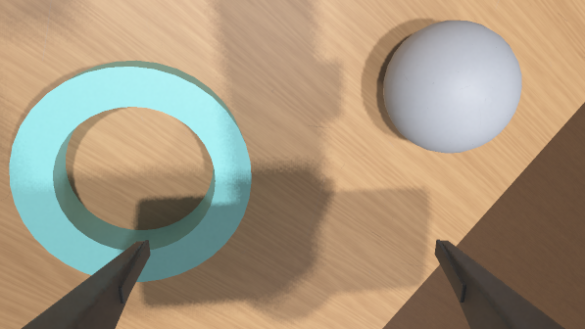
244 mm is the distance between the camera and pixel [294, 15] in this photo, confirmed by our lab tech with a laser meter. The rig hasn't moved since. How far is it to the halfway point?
It works out to 122 mm.
